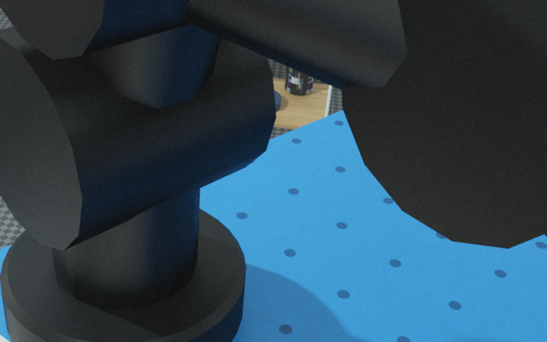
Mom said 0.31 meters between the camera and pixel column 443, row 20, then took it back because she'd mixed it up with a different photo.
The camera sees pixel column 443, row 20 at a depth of 0.25 meters.
